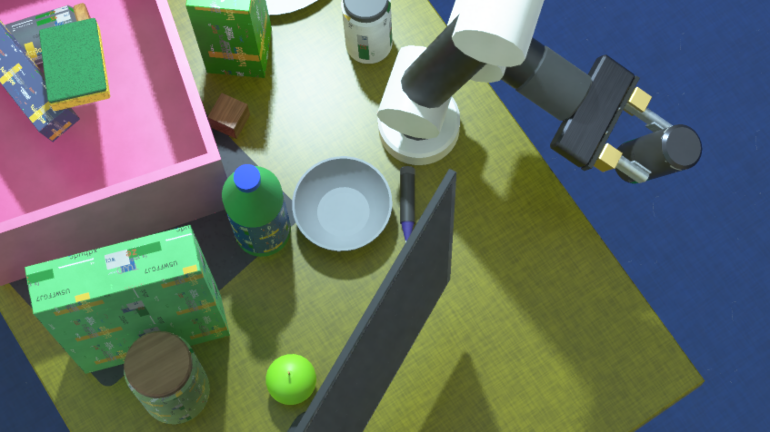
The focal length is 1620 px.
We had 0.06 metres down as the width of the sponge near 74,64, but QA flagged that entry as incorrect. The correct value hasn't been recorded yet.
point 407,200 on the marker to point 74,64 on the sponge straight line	0.44 metres.
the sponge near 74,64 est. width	0.07 metres.
